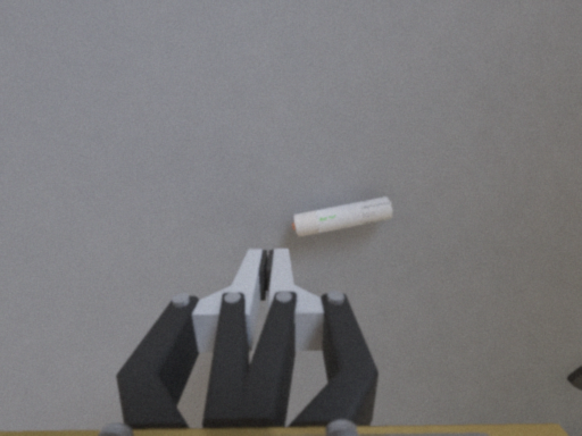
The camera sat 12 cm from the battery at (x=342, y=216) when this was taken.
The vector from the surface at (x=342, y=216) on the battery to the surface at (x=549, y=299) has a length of 13.2 cm.
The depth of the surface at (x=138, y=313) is 15.1 cm.
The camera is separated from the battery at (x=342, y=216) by 12 cm.
